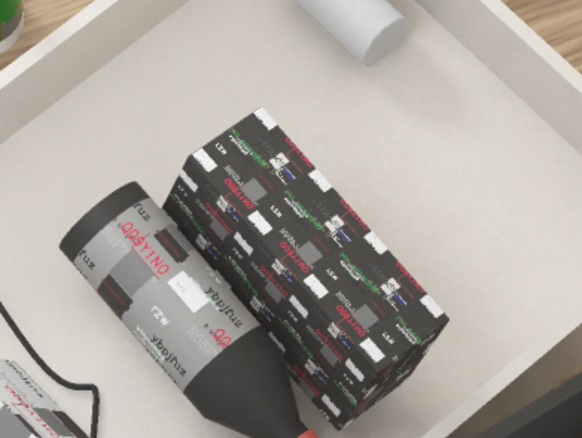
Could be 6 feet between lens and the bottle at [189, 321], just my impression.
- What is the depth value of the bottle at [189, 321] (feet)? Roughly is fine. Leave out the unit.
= 8
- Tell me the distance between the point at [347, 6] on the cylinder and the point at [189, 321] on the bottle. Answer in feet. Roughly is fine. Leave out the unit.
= 1
